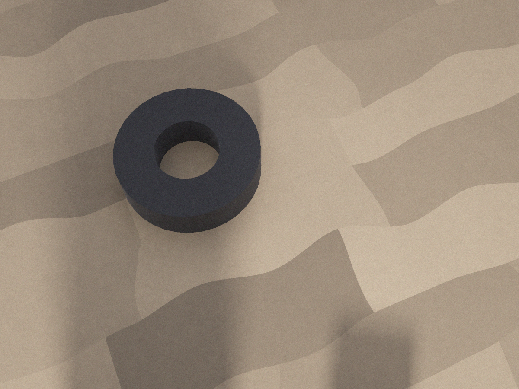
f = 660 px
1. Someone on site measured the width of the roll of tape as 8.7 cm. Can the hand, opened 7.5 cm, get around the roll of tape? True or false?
False
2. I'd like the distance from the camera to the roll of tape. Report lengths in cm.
About 40.3 cm
